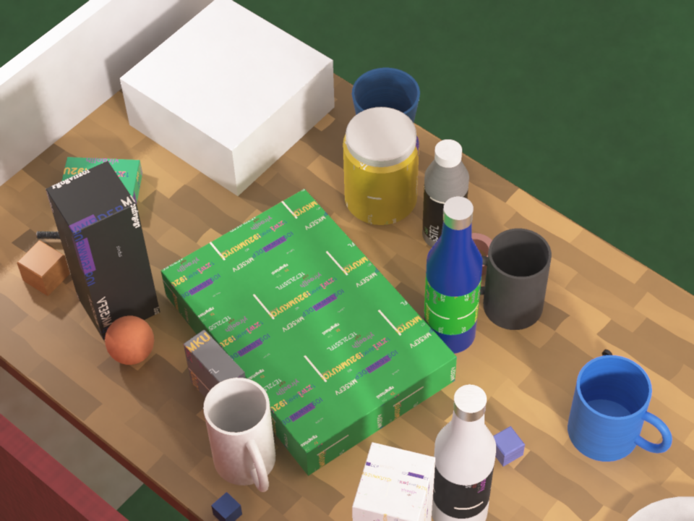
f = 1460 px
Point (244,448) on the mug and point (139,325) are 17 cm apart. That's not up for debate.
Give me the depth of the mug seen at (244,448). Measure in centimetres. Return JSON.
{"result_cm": 119}
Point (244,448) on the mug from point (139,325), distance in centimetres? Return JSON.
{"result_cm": 17}
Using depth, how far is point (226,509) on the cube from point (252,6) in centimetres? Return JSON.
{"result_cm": 154}
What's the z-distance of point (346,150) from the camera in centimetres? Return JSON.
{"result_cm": 134}
